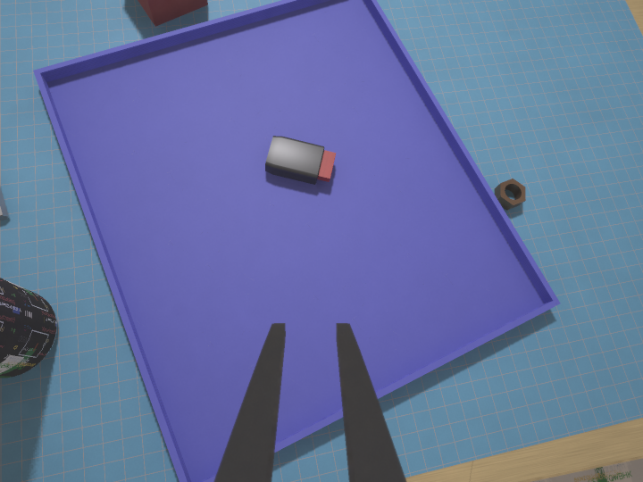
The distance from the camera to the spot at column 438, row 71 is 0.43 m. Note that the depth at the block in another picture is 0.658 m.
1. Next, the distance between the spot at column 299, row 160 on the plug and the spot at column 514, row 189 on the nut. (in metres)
The direct distance between the spot at column 299, row 160 on the plug and the spot at column 514, row 189 on the nut works out to 0.184 m.
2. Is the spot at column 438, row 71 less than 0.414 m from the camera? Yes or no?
no
